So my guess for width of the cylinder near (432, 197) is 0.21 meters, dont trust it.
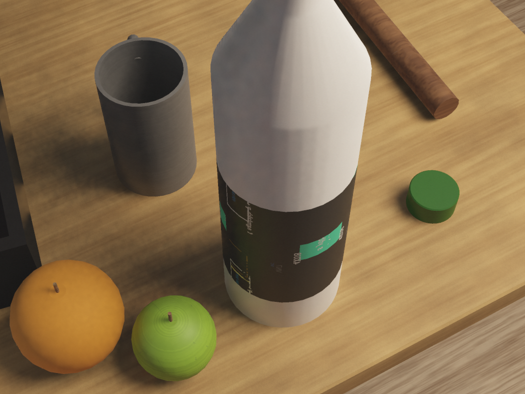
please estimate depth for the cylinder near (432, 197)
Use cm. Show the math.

Physical size ≈ 3.8 cm
Opposite edges: (408, 190), (456, 202)
Size in the image = √((456 - 408)² + (202 - 190)²) = 49 px
Focal length ≈ 870 px
Distance = focal length × physical size / size in the image = 870 × 3.8 / 49 = 67.5 cm
